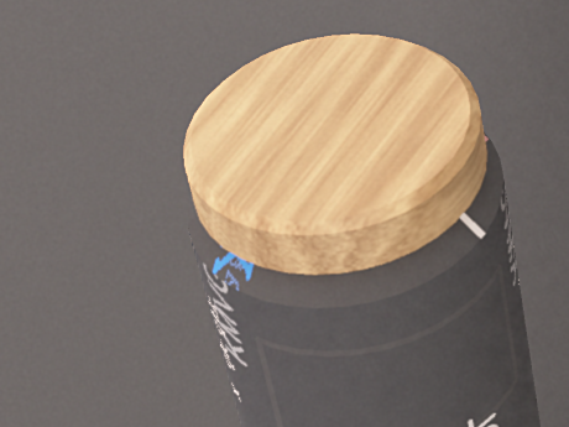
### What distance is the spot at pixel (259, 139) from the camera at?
52.8 centimeters

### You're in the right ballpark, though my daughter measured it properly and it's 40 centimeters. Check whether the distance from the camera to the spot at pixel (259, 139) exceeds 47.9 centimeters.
nope

